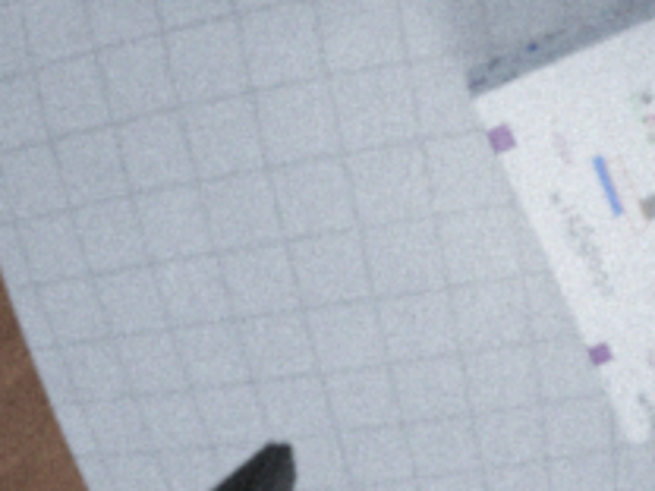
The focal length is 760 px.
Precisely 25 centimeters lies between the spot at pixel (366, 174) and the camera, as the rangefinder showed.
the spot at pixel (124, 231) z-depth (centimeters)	27
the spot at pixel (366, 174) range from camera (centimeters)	25
